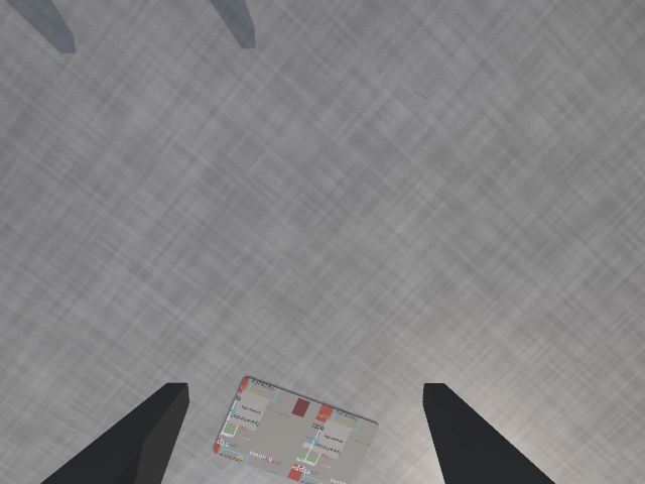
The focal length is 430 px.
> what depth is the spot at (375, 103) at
21.4 centimetres
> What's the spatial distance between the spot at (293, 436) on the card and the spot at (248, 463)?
3.3 centimetres
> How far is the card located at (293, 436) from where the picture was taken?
25.4 centimetres
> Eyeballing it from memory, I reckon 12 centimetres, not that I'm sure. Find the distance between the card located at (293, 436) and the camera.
25.4 centimetres
